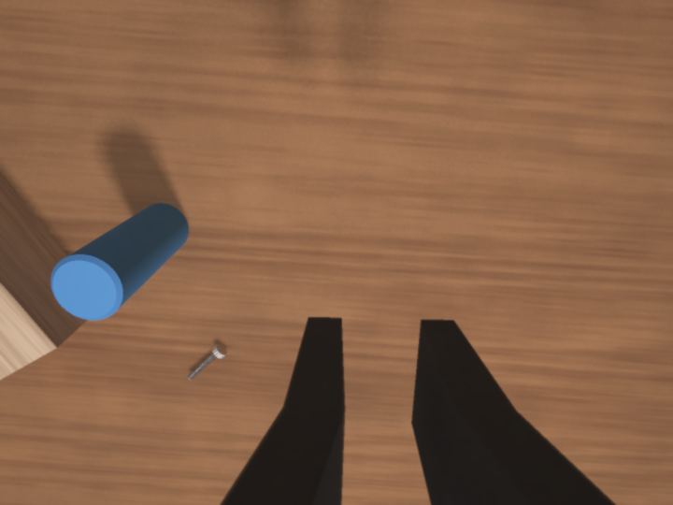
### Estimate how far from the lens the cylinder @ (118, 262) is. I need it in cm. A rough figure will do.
16cm

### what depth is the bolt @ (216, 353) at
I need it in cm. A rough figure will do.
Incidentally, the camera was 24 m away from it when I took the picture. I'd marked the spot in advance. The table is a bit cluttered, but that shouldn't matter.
About 24cm, going by the photo. Is 24 m a typo?

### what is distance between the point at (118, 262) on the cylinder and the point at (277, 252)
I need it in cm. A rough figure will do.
8cm

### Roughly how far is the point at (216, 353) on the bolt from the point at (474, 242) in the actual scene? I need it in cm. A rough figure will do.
14cm

